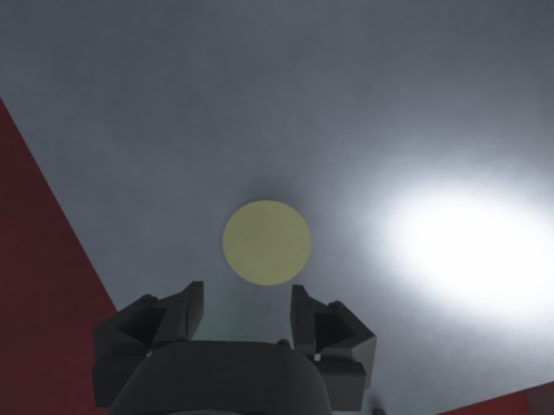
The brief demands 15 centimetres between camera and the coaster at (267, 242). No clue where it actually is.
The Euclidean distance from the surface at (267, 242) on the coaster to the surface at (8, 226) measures 131 centimetres.
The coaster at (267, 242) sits 24 centimetres from the camera.
